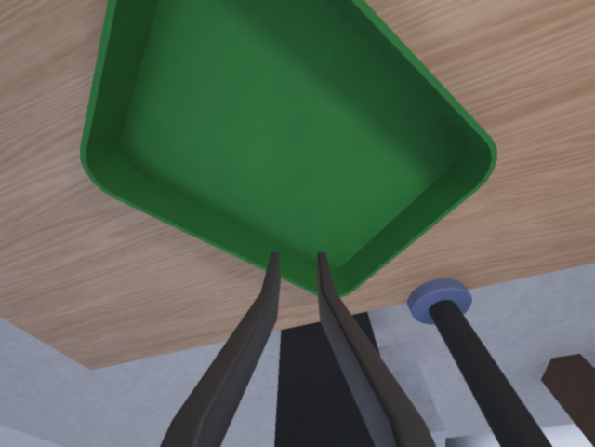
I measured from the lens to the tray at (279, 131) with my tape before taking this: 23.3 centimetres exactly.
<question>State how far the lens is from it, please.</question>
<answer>23.3 centimetres.</answer>
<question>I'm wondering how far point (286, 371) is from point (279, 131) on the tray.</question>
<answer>158.2 centimetres</answer>
